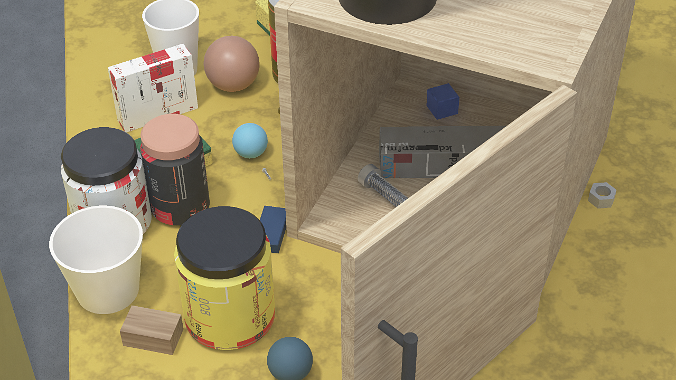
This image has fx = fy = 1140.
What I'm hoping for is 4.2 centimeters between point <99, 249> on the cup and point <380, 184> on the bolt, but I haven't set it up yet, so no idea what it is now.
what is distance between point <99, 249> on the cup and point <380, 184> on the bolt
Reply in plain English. Measured in 3D, the distance from point <99, 249> on the cup to point <380, 184> on the bolt is 30.1 centimeters.
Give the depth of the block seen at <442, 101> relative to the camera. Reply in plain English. The range from the camera to the block seen at <442, 101> is 130 centimeters.
